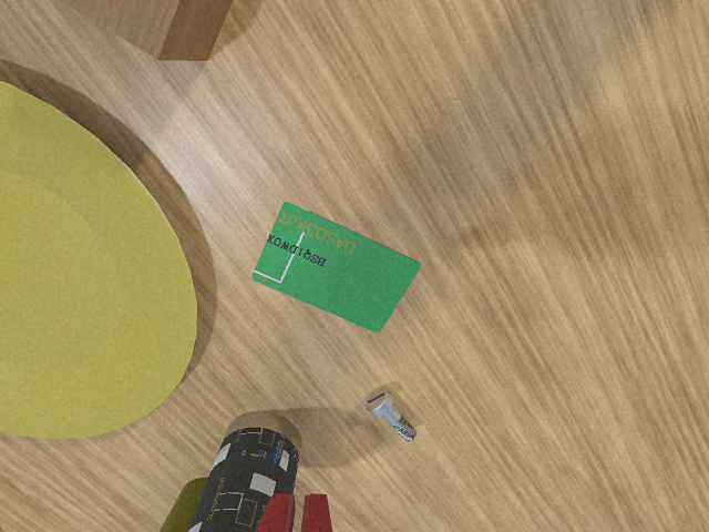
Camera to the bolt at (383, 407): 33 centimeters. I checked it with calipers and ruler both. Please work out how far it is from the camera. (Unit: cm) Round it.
33 centimeters.
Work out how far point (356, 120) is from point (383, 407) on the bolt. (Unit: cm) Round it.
21 centimeters.
